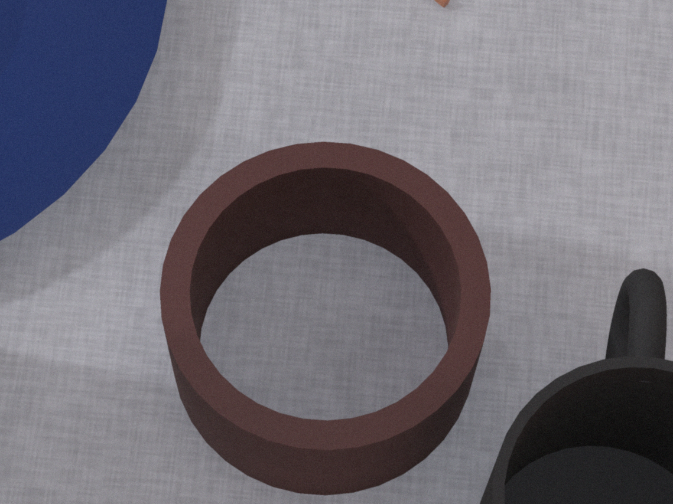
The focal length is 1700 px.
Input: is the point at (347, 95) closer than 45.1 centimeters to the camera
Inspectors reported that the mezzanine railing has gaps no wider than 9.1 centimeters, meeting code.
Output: no
